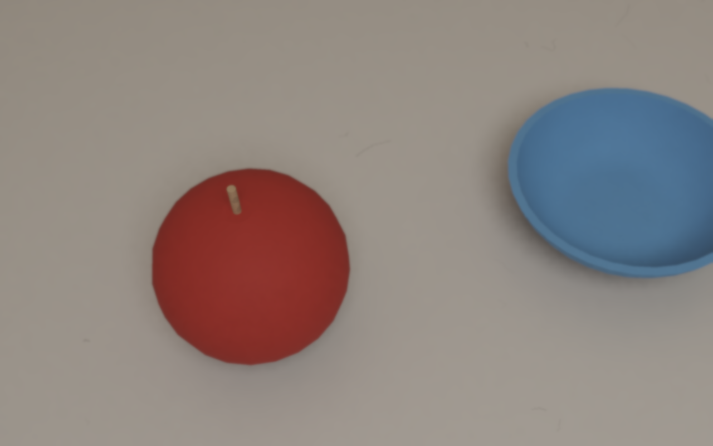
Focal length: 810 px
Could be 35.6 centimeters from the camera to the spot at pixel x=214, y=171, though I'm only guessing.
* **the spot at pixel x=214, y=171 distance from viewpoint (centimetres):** 31.8
